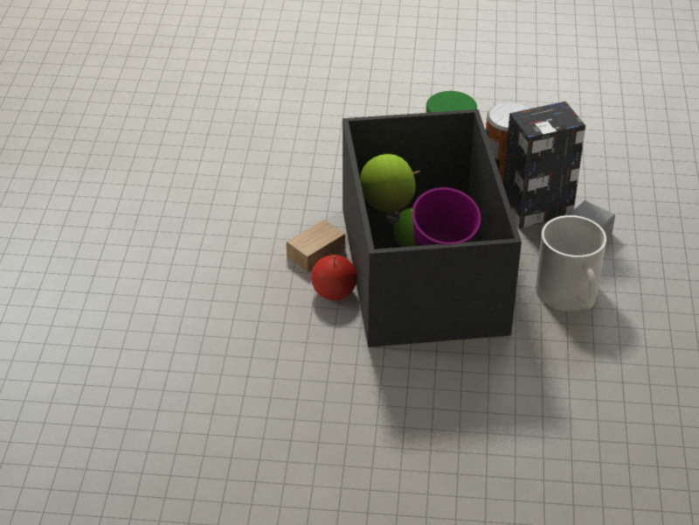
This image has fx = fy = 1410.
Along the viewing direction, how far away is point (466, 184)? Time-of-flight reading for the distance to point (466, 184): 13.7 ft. That's given as 13.7 ft.
